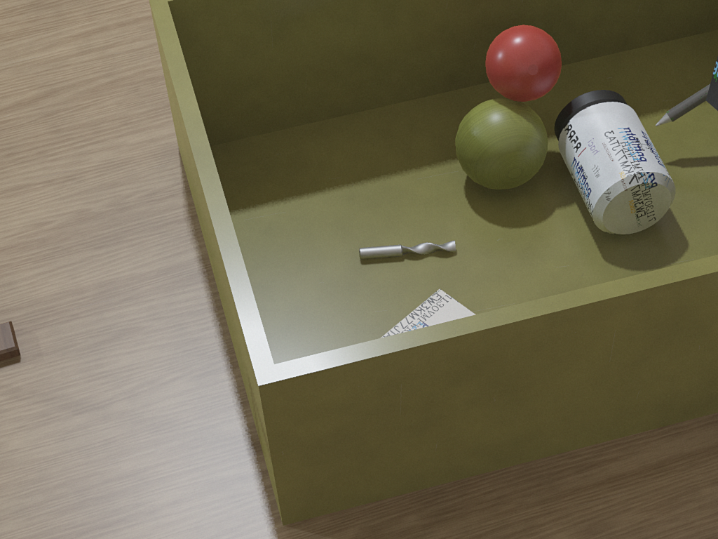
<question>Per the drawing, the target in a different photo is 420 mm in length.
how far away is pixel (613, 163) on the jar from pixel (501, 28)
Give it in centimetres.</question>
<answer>18.8 cm</answer>
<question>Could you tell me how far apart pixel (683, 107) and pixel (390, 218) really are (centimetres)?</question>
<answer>25.9 cm</answer>
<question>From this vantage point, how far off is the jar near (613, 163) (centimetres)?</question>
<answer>129.9 cm</answer>
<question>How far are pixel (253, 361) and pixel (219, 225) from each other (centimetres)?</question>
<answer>12.2 cm</answer>
